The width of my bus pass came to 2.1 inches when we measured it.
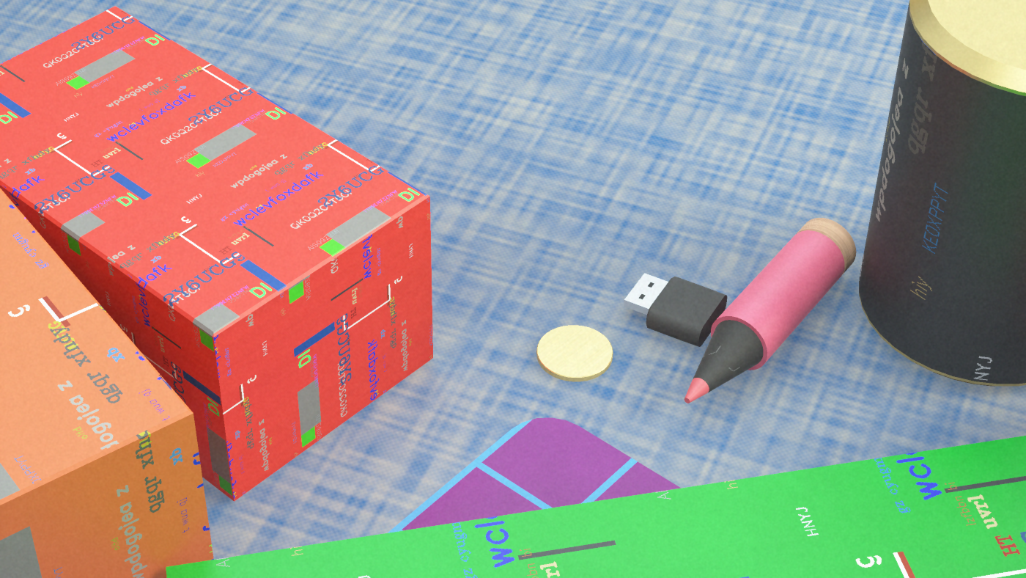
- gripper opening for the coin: 1 inch
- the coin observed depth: 22 inches
